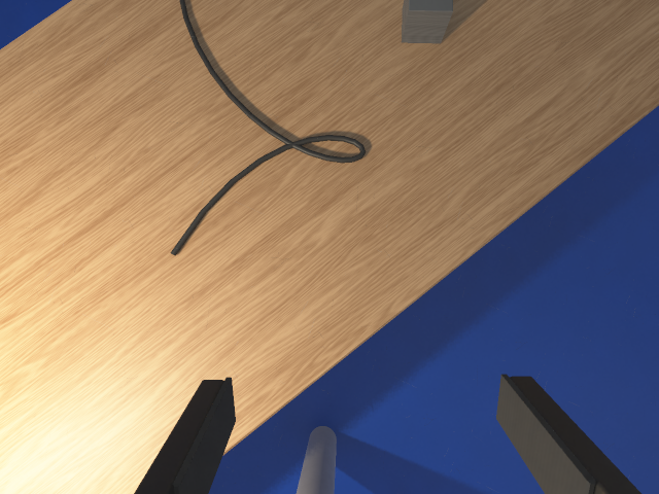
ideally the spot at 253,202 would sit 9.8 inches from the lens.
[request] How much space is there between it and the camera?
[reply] ~14.2 inches
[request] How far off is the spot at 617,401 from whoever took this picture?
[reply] ~43 inches
